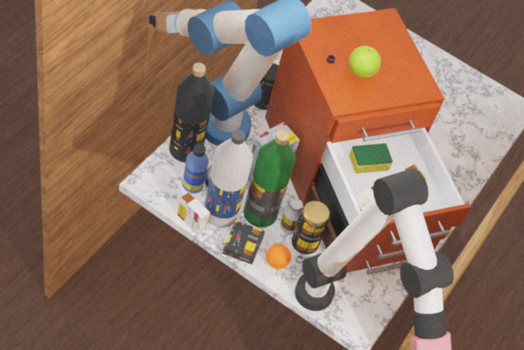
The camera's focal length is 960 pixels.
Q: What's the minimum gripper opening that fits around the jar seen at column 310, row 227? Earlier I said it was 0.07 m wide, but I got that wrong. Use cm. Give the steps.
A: Depth ≈ 226.7 cm
Endpoints: (297, 222), (323, 232)
Size in pixels = √((323 - 297)² + (232 - 222)²) = 28 px
Actual size = depth · size in pixels / focal length = 226.7 · 28 / 960 = 6.6 cm
